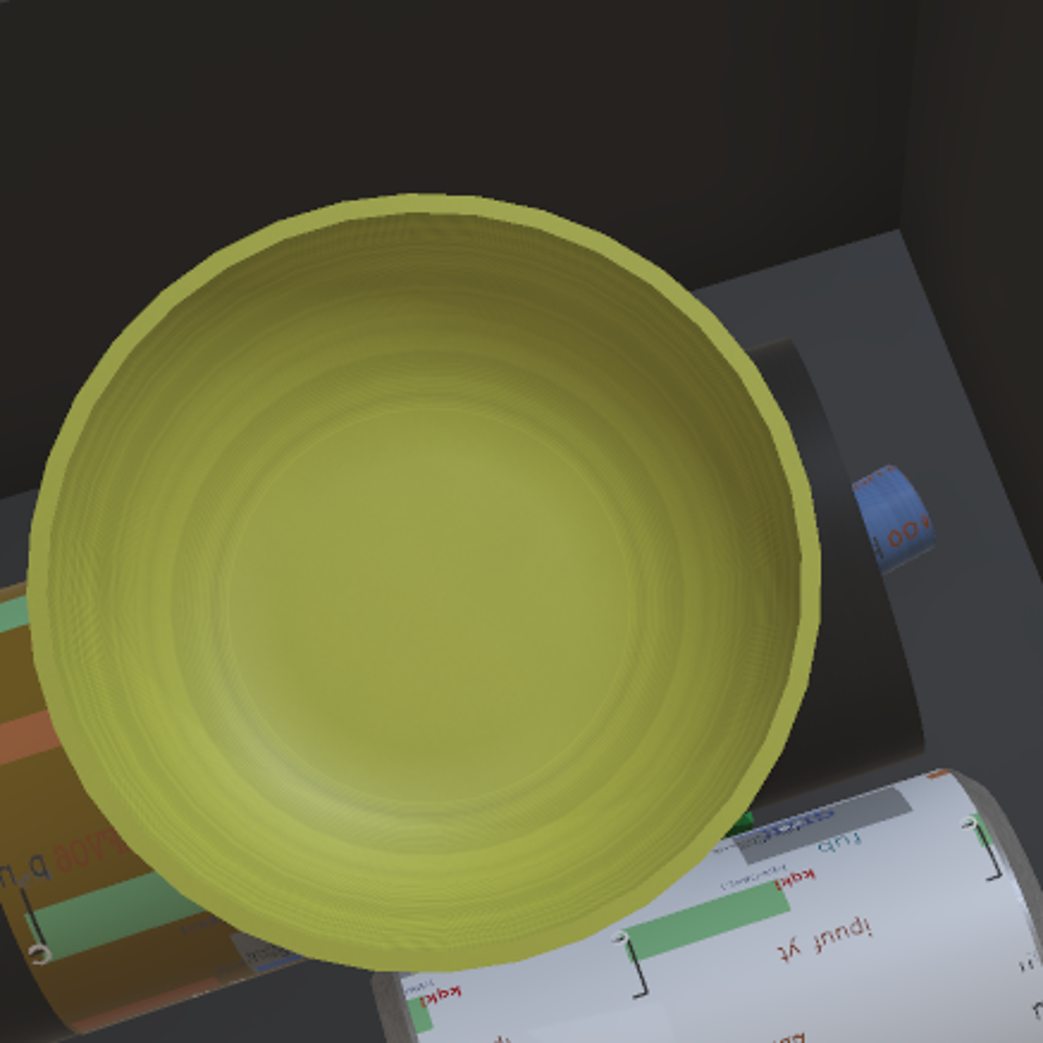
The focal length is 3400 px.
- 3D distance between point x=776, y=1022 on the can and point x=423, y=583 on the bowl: 9.2 centimetres
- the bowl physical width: 11.9 centimetres
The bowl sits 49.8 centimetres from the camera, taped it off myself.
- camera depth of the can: 50.7 centimetres
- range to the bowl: 49.8 centimetres
